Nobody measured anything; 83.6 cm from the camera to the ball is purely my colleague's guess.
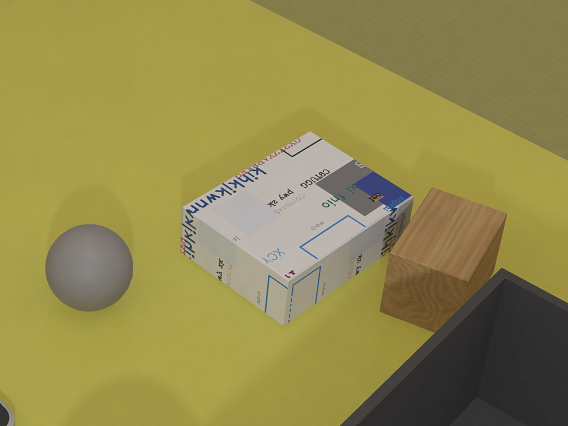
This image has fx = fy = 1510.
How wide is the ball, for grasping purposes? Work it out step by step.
Distance from the camera ~ 68.2 cm
Endpoints: (45, 267), (132, 267)
Apparent span = 132 - 45 = 87 px
True span = distance from the camera * apparent span / focal length = 68.2 * 87 / 1510 = 3.9 cm
